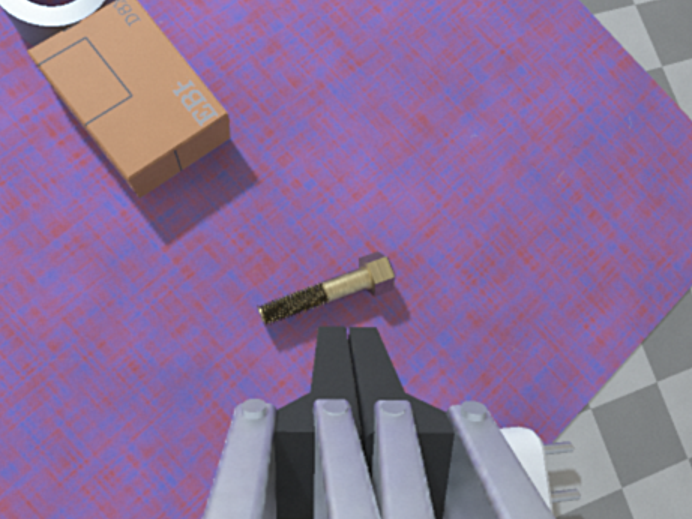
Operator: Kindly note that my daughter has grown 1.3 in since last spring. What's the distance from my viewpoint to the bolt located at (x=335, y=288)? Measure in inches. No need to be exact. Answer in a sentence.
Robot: The bolt located at (x=335, y=288) sits about 8 in away.
